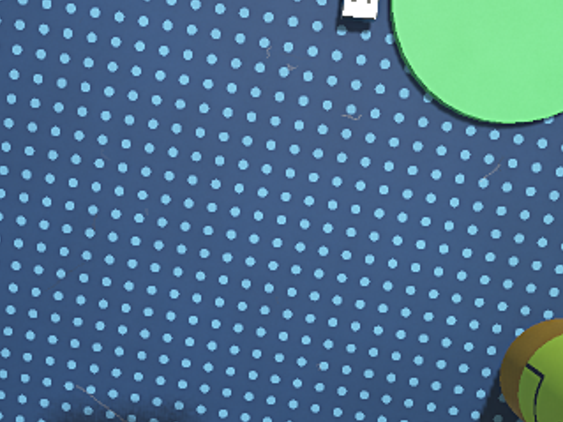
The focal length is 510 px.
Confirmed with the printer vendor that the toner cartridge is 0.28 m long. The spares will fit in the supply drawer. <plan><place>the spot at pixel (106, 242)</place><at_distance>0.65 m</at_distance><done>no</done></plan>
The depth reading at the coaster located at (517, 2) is 0.188 m.
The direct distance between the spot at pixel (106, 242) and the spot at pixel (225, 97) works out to 0.072 m.
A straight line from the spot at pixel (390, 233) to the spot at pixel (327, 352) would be 0.053 m long.
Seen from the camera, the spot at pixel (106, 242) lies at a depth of 0.193 m.
